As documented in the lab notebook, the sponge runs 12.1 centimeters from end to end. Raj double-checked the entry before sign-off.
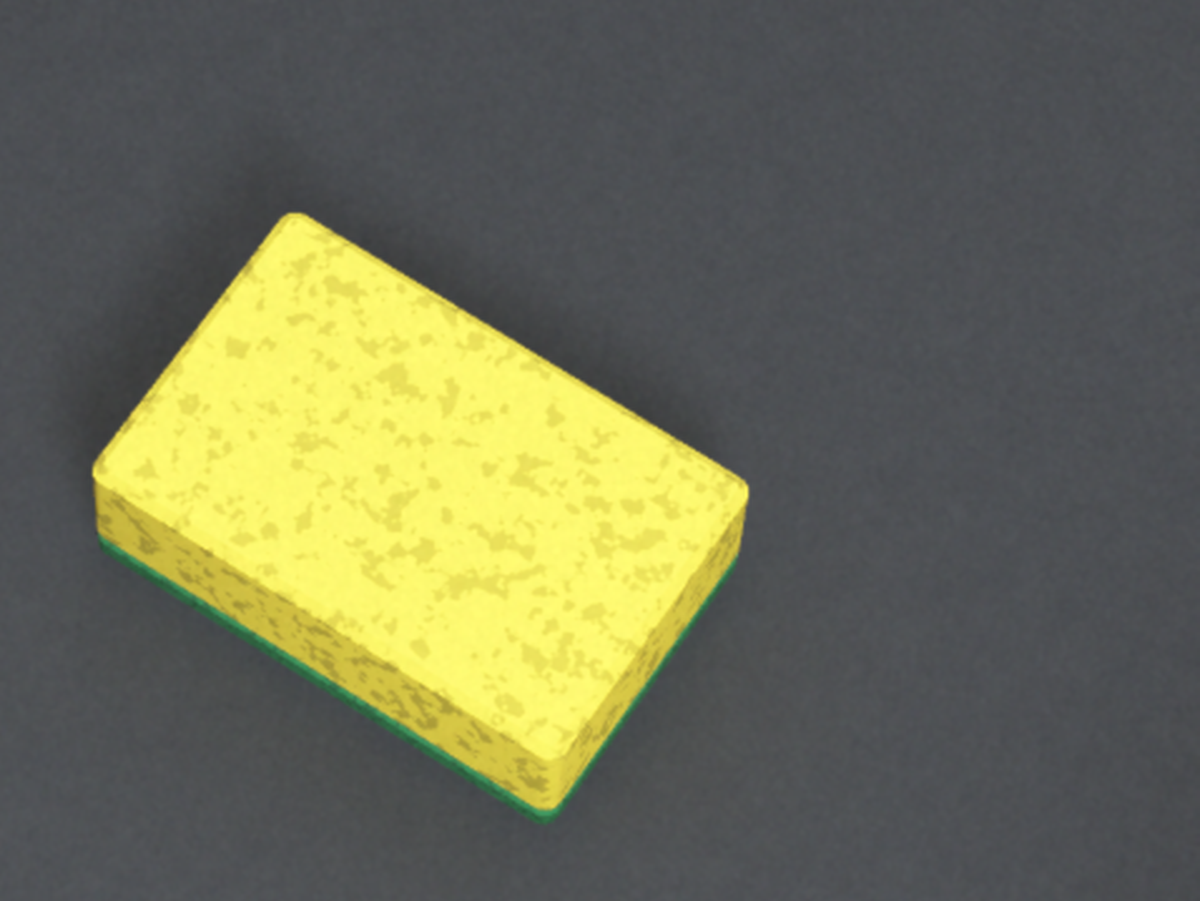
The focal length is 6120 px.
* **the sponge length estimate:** 12.1 centimeters
